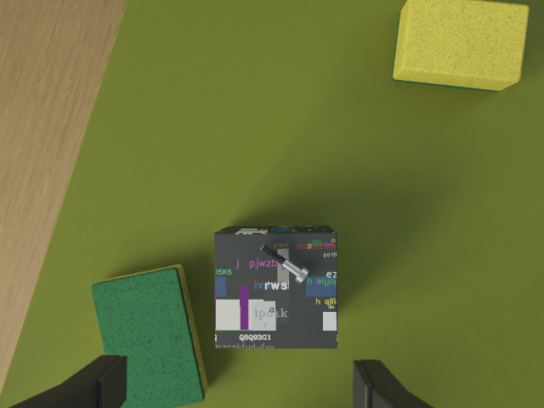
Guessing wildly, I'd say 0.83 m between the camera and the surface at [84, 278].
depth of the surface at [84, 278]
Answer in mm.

426

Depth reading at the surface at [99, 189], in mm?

424

